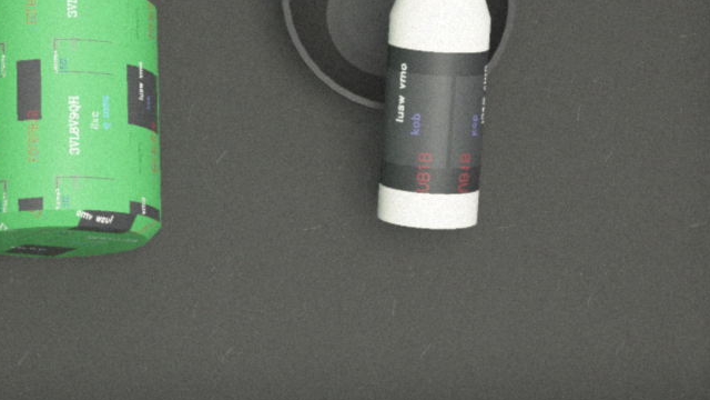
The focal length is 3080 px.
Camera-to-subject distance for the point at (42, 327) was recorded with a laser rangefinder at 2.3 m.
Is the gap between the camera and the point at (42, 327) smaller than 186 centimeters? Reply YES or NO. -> NO
